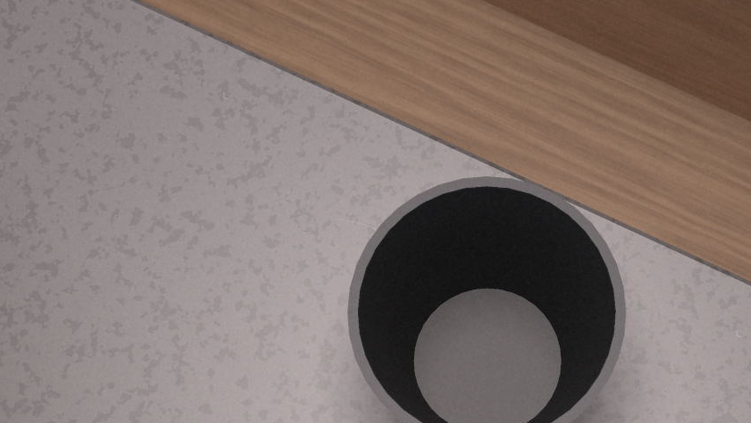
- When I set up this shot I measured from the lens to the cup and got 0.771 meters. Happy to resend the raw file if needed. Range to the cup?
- You said it's 0.771 meters.
